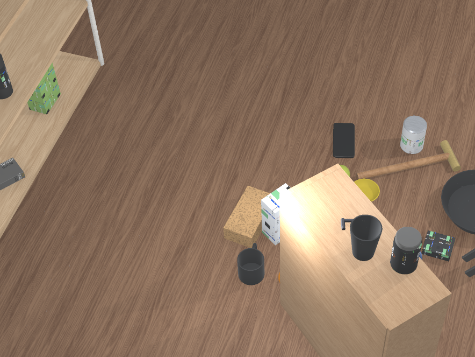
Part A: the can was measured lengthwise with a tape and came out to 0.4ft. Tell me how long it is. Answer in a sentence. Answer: The span of the can along its longest direction is 0.4ft.
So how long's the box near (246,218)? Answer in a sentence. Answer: The overall length of the box near (246,218) works out to 0.6ft.
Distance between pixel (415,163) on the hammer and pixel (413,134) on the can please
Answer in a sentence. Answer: The segment joining pixel (415,163) on the hammer and pixel (413,134) on the can has a length of 0.3ft.
